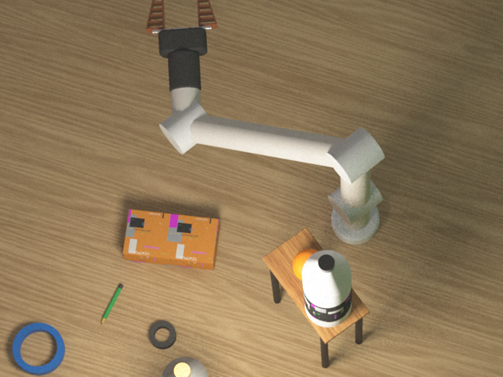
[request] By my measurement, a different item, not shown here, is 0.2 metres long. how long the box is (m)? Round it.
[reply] 0.2
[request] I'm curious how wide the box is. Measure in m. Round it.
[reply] 0.1
